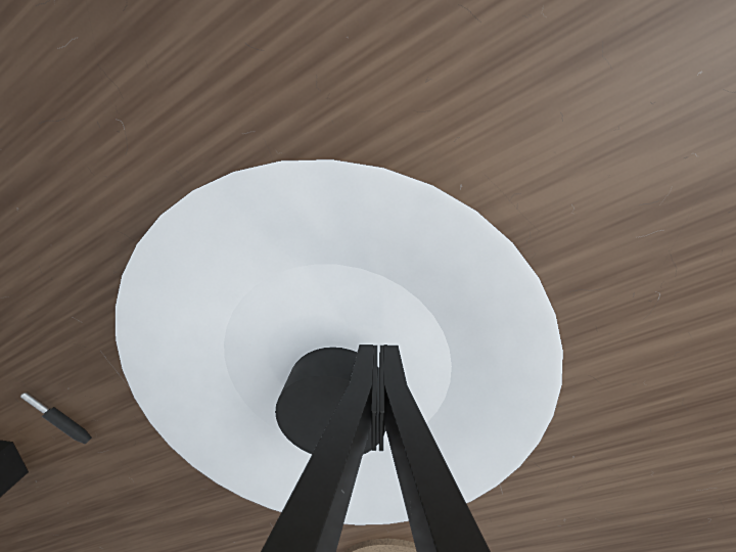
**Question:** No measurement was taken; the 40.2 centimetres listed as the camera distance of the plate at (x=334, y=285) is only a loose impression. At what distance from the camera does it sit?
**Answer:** ~14.9 centimetres

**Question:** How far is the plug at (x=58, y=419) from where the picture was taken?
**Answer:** ~20.3 centimetres

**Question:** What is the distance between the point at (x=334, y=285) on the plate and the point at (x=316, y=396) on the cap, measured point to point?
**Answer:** ~5.4 centimetres

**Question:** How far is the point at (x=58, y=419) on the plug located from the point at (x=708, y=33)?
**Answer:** ~37.7 centimetres

